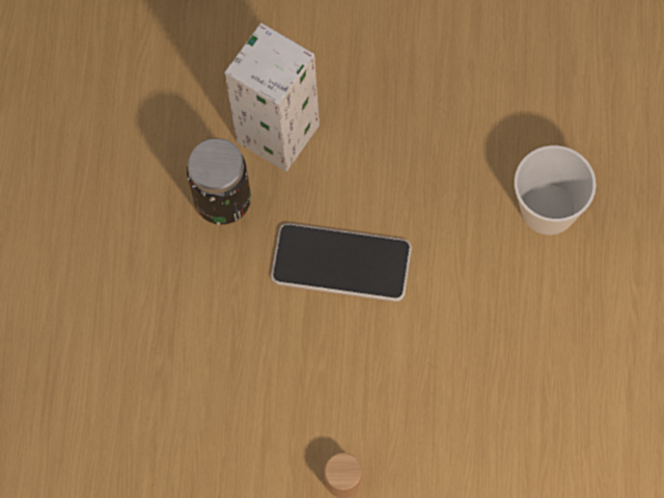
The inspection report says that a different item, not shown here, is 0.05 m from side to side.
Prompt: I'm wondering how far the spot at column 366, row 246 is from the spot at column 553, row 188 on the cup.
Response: Approximately 0.23 m

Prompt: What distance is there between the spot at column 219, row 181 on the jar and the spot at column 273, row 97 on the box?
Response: Approximately 0.12 m

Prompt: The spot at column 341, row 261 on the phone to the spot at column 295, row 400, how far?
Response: Approximately 0.17 m

